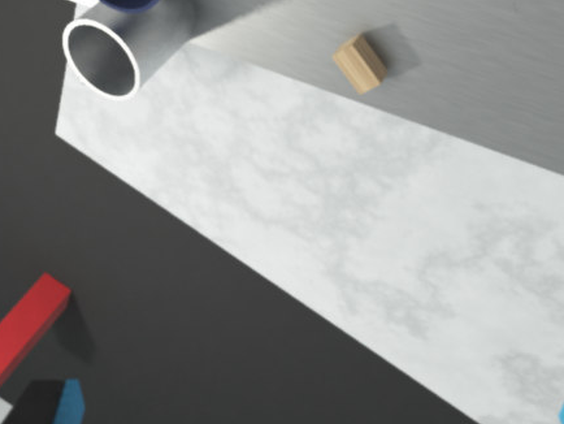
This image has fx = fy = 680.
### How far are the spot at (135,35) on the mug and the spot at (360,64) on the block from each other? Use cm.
17.1

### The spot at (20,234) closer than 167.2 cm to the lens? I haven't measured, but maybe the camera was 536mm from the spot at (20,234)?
No

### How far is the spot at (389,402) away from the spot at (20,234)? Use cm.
150.9

